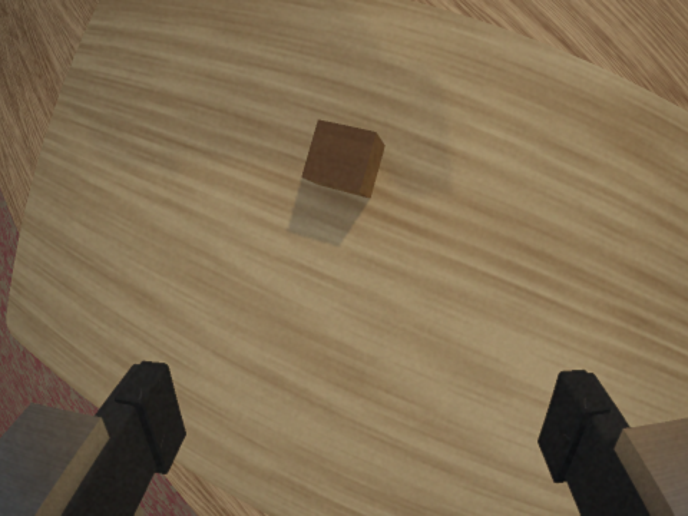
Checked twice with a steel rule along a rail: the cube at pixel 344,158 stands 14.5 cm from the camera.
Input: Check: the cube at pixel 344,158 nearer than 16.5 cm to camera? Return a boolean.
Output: true
